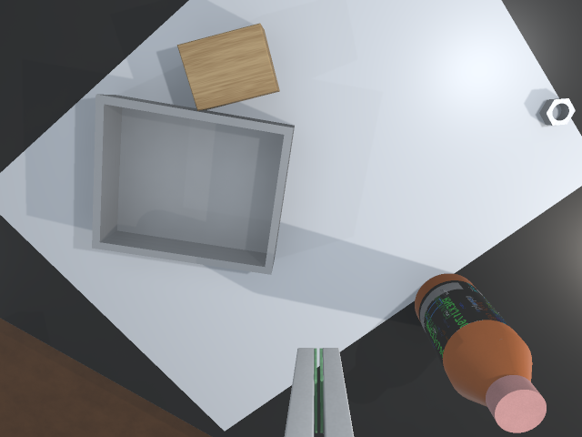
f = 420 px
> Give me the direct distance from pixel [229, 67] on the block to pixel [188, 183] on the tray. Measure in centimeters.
About 9.9 cm
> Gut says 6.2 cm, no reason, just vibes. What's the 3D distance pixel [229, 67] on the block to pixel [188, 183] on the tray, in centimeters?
About 9.9 cm
